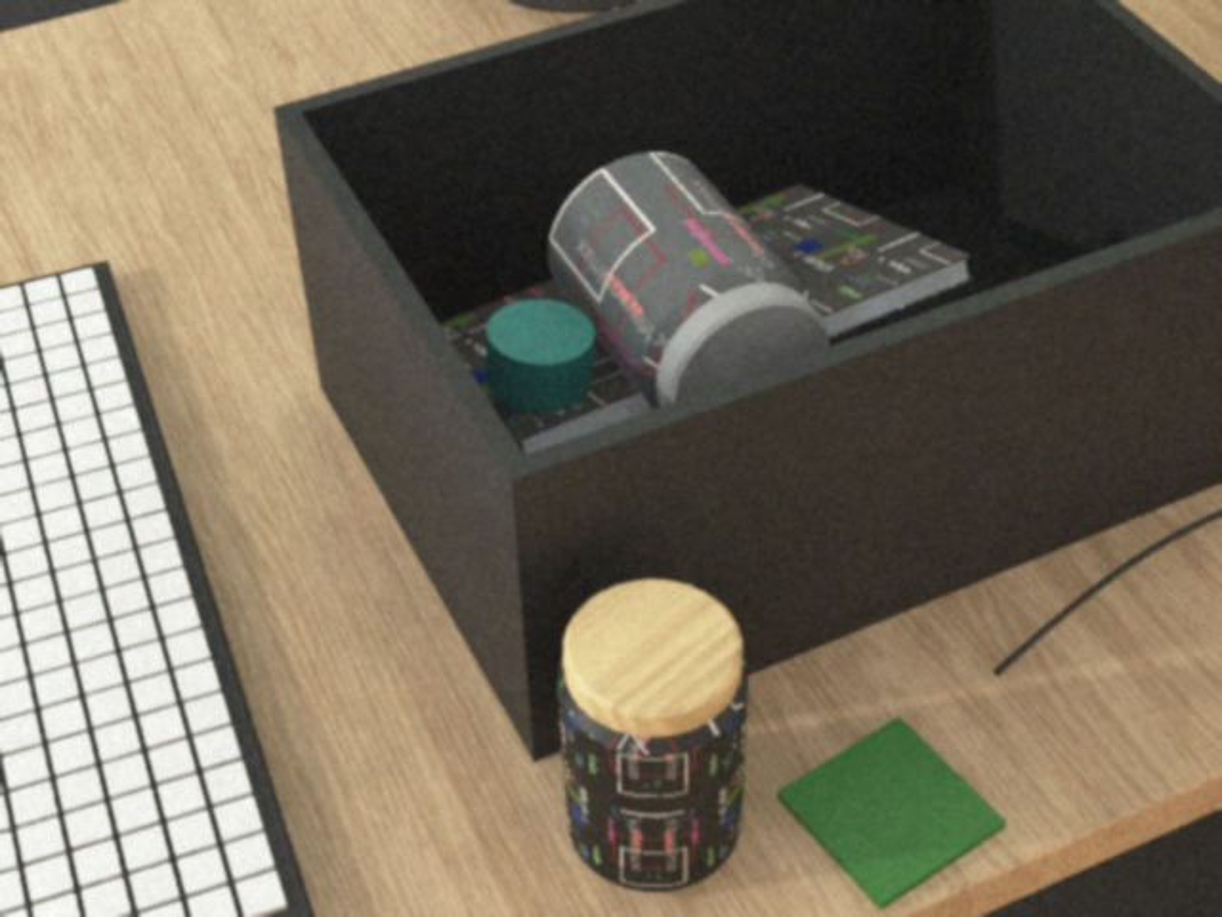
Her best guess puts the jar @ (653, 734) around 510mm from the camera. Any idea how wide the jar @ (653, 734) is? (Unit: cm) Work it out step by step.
Depth ≈ 74.4 cm
Opposite edges: (562, 735), (745, 735)
Size in pixels = 745 - 562 = 183 px
Focal length ≈ 1990 px
Physical size = depth · size in pixels / focal length = 74.4 · 183 / 1990 = 6.8 cm
